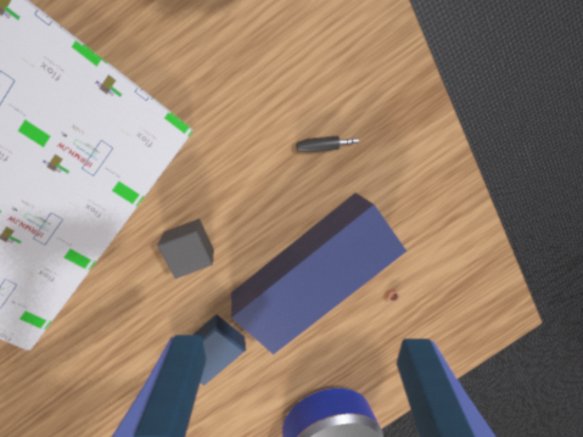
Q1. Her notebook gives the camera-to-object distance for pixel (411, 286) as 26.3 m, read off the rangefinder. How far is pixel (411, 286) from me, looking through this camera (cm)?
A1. About 26.3 centimetres, going by the photo. Is 26.3 m a typo?

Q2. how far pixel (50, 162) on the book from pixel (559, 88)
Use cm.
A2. 135.7 centimetres

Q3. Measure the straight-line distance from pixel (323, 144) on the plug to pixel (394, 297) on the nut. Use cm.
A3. 14.2 centimetres

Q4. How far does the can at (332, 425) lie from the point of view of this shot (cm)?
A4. 24.9 centimetres

